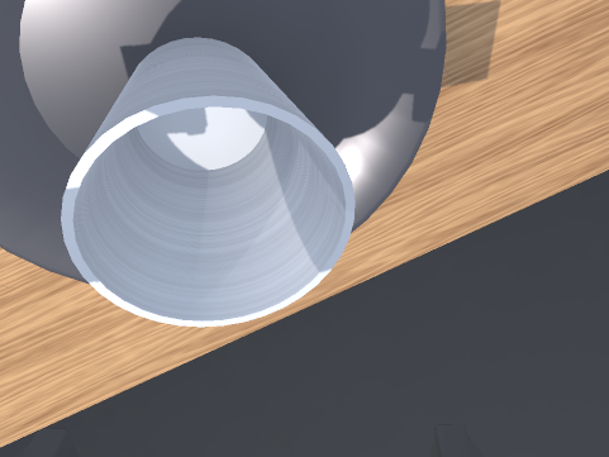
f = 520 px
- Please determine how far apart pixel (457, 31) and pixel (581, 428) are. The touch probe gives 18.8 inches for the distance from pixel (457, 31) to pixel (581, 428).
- It's 18.8 inches, as stated.
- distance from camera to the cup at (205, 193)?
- 9 inches.
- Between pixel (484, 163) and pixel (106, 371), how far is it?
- It comes to 9.8 inches.
